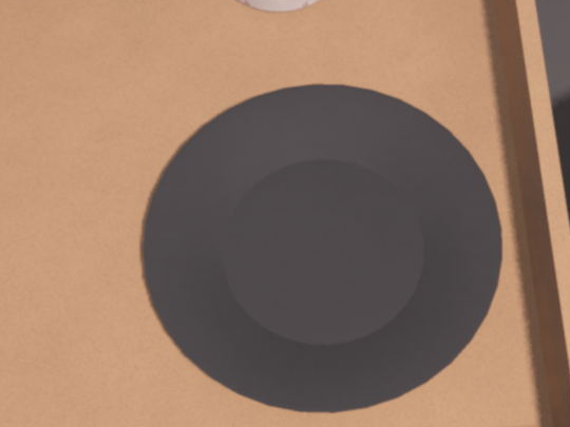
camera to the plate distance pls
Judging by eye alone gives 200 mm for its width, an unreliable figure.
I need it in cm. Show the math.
True size ≈ 20.6 cm
Edges: (144, 248), (501, 248)
Size in pixels = 501 - 144 = 357 px
Focal length ≈ 1360 px
Distance from the camera = focal length * true size / size in pixels = 1360 * 20.6 / 357 = 78.5 cm
